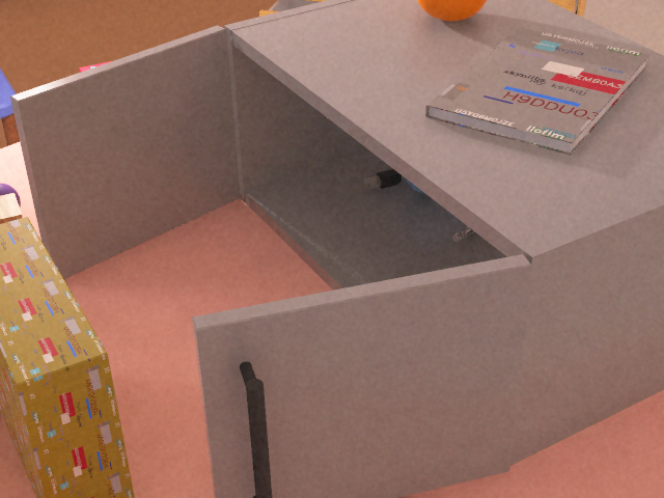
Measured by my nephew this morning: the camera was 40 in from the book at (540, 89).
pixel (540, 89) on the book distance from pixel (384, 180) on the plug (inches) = 13
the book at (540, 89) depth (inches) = 40
